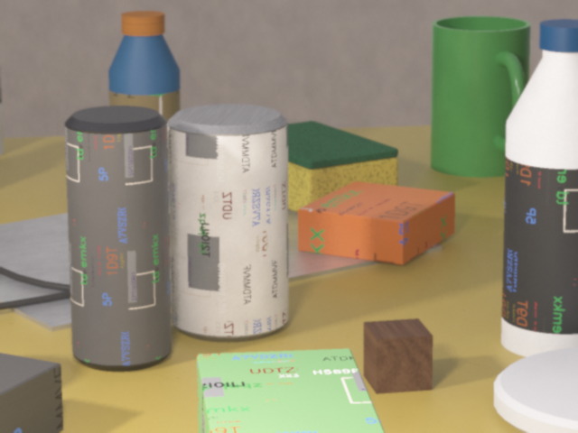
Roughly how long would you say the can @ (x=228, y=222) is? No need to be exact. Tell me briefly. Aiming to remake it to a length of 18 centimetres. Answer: 13 centimetres end to end.
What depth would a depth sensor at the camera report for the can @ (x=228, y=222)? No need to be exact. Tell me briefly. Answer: I'd estimate 107 centimetres.
